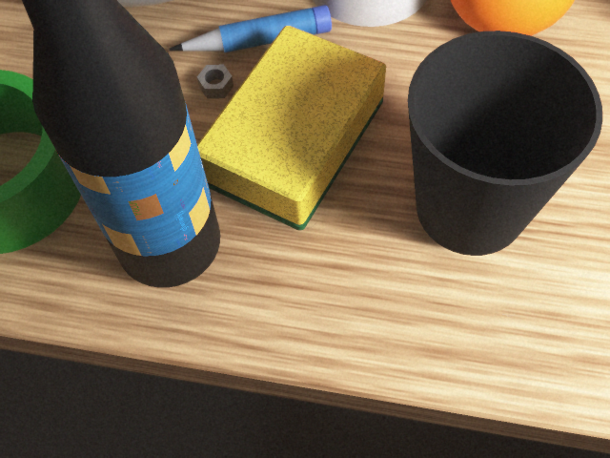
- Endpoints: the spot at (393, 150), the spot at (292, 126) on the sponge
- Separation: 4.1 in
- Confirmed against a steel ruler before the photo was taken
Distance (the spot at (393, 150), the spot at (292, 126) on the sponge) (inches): 4.1
